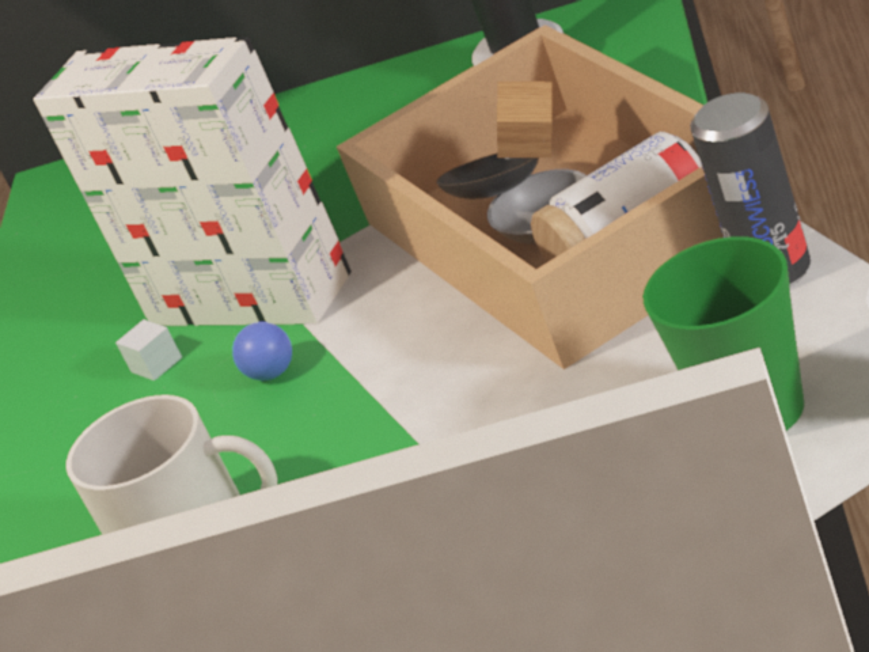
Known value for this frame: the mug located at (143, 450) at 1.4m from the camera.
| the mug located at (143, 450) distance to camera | 1.4m |
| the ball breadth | 0.04m |
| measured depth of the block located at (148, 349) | 1.56m |
